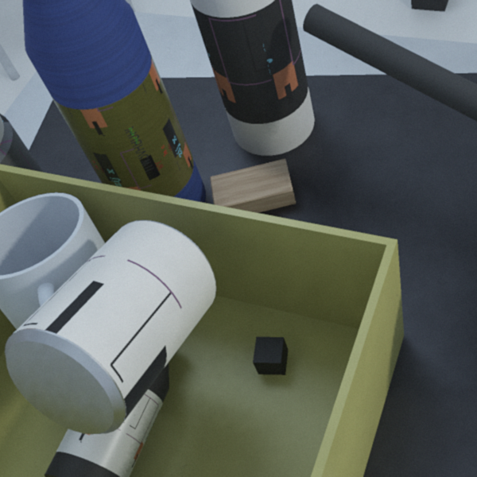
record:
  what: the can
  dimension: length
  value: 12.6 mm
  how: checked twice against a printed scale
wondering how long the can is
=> I think there's been a mix-up: it looks like 12.6 cm, not 12.6 mm.
